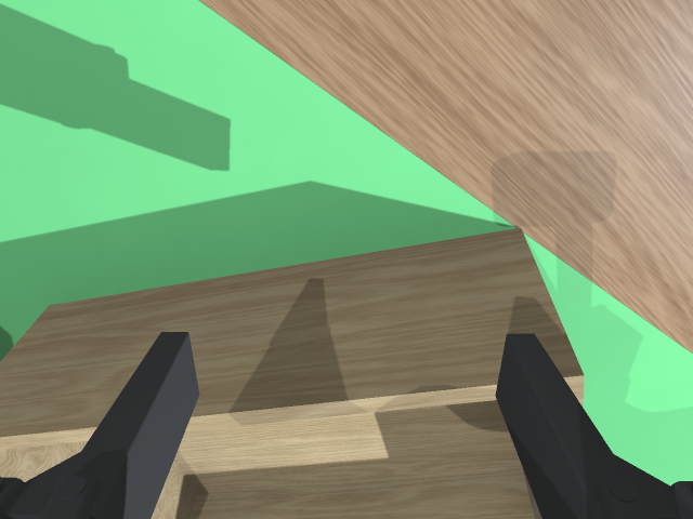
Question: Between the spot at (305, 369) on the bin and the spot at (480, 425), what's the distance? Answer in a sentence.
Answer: The segment joining the spot at (305, 369) on the bin and the spot at (480, 425) has a length of 166 millimeters.

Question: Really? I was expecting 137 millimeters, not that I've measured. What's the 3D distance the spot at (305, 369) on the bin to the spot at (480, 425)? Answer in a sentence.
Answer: Between the spot at (305, 369) on the bin and the spot at (480, 425), the distance is 166 millimeters.

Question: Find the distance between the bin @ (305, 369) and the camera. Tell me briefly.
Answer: The camera is separated from the bin @ (305, 369) by 183 millimeters.

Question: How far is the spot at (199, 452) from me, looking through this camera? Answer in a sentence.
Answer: The z-distance from the camera to the spot at (199, 452) is 339 millimeters.

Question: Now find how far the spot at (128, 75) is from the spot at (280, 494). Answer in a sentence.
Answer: From the spot at (280, 494) to the spot at (128, 75) it is 294 millimeters.

